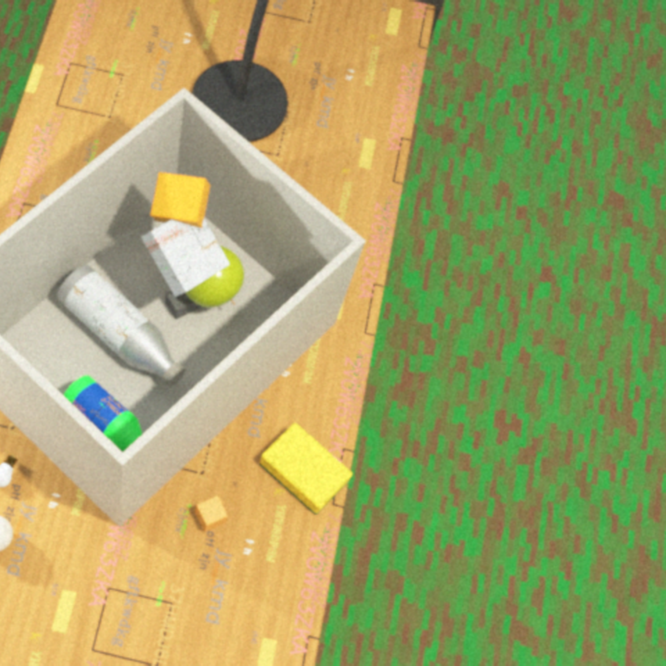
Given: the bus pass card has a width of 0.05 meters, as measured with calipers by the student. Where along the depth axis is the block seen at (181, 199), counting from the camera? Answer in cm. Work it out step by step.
Physical size ~ 6.4 cm
Opposite edges: (154, 196), (206, 203)
Apparent size = sqrt((206 - 154)**2 + (203 - 196)**2) = 52 px
Focal length ~ 1320 px
Distance = focal length * physical size / apparent size = 1320 * 6.4 / 52 = 162.5 cm
